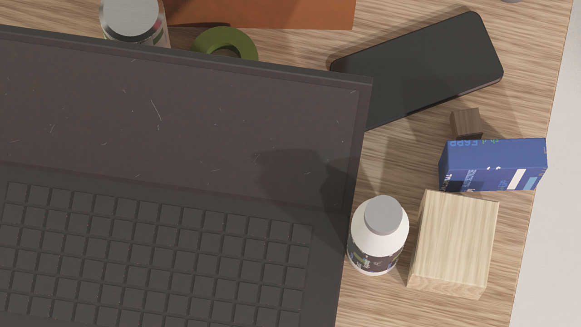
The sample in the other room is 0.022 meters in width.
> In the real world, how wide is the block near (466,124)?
0.03 meters
